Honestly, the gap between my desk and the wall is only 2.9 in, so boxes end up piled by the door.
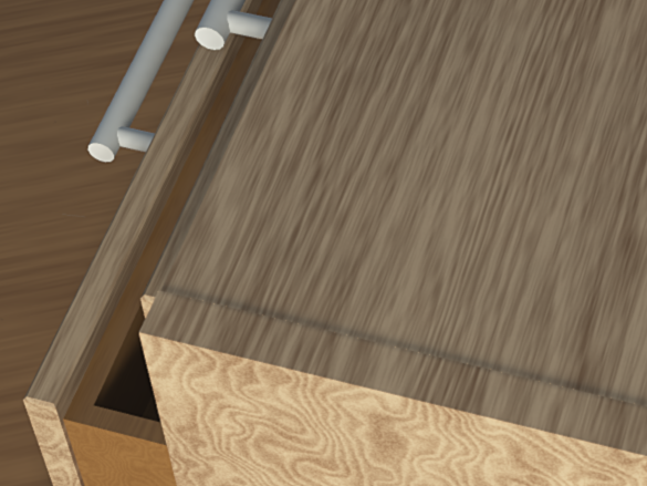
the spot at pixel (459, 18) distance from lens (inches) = 24
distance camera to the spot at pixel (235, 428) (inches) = 23
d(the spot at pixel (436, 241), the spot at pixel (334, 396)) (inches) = 2
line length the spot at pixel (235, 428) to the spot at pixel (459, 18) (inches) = 6
